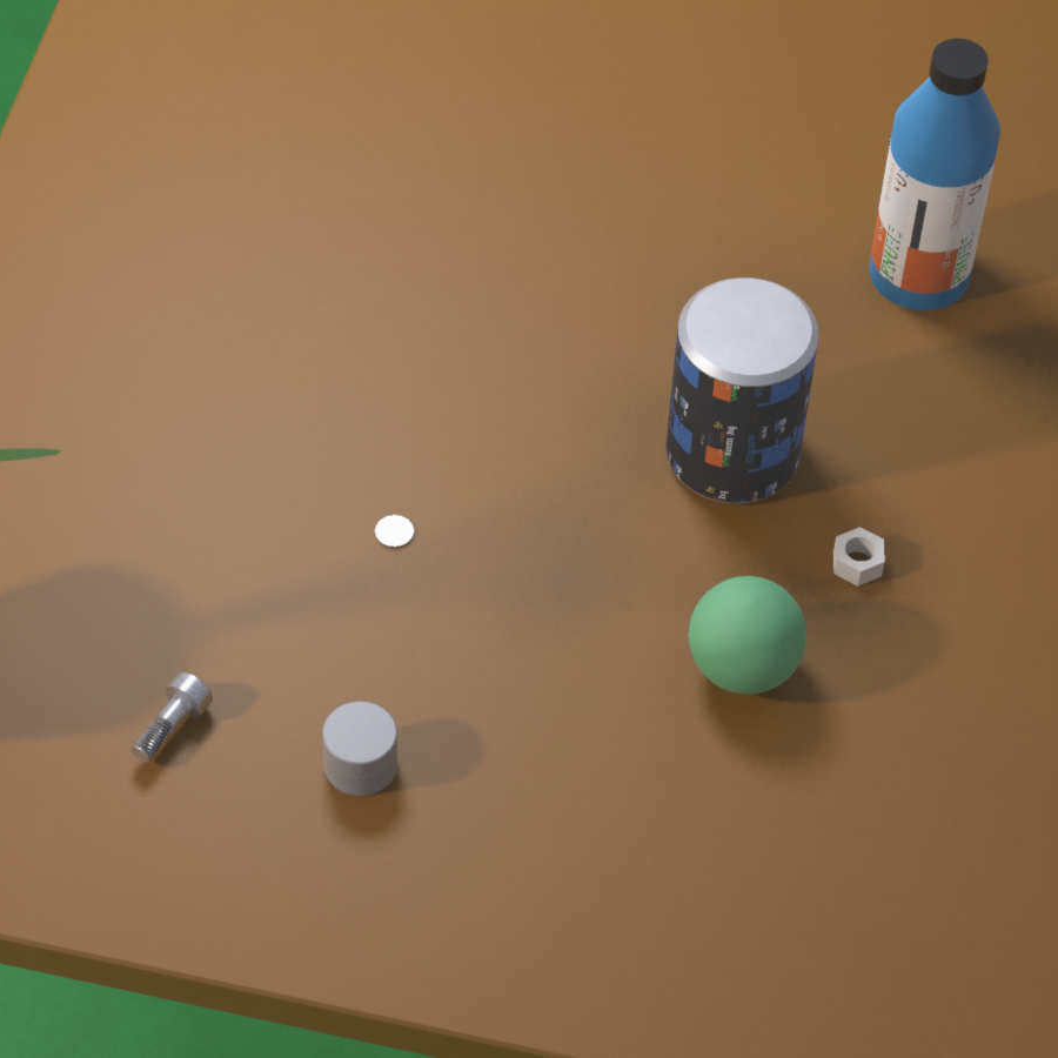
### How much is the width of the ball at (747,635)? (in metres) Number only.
0.06

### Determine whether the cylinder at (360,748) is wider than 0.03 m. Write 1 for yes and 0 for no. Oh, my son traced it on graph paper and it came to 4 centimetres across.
1.

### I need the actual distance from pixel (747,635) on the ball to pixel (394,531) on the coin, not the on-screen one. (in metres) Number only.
0.23

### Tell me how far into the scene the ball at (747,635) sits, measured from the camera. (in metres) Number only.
1.76

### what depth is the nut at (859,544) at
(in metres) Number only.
1.87

